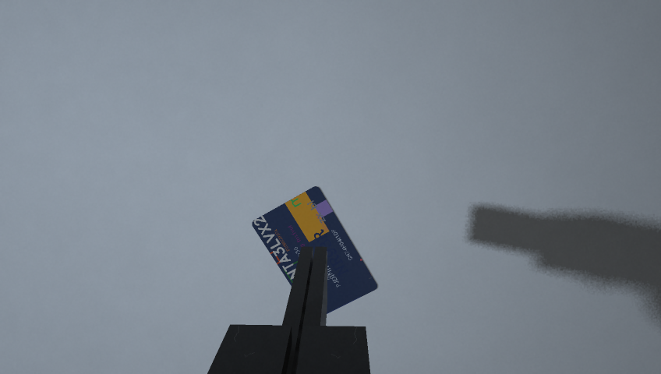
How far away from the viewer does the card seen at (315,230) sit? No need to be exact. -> about 25 centimeters
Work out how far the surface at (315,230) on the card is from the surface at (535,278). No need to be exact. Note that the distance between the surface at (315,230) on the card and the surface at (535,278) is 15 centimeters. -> 15 centimeters
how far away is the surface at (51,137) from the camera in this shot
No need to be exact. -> about 24 centimeters
